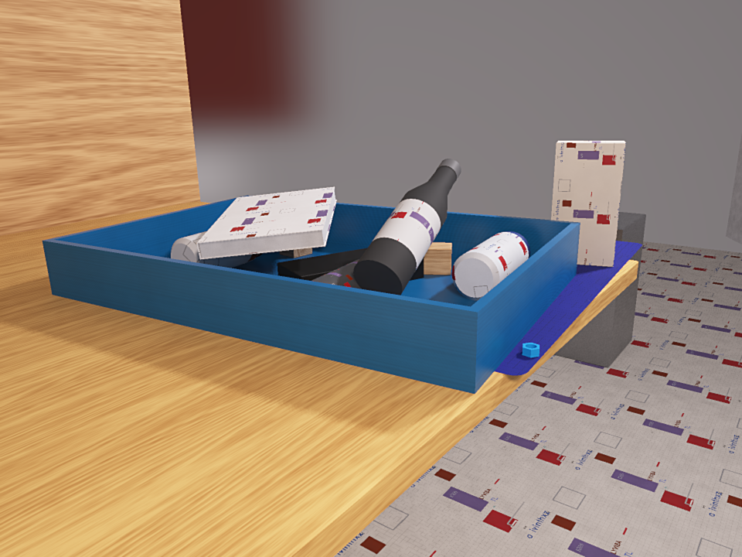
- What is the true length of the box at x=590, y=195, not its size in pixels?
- 178 millimeters or so.
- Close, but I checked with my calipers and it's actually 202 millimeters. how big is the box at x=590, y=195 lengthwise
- 202 millimeters end to end.
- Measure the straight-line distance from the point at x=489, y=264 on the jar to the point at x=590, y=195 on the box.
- It comes to 284 millimeters.
